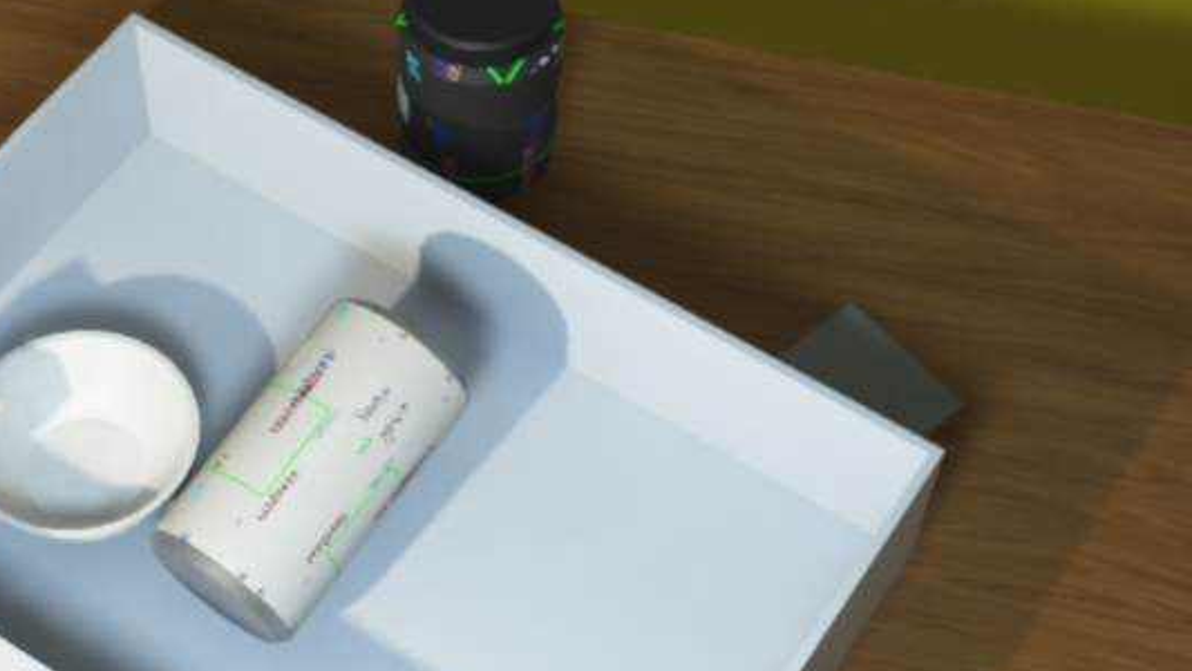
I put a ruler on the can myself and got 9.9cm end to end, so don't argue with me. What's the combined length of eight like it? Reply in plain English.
That would be 79.2cm.
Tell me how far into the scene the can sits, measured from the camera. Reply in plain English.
The depth is 70.5cm.
